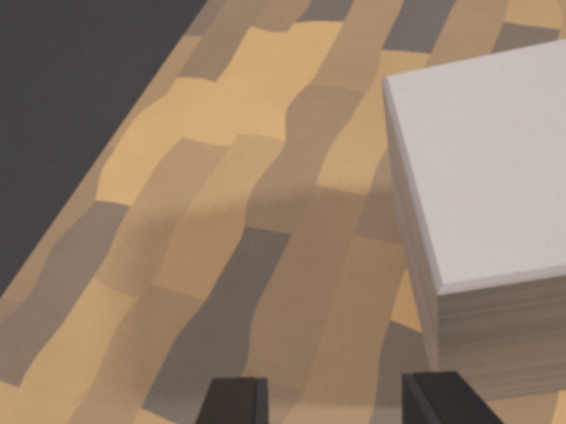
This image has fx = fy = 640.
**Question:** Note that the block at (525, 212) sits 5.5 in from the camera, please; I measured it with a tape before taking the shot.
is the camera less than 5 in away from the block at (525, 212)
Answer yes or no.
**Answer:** no

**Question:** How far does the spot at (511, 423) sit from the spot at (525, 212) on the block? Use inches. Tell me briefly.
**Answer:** Straight line: 2.9 in.

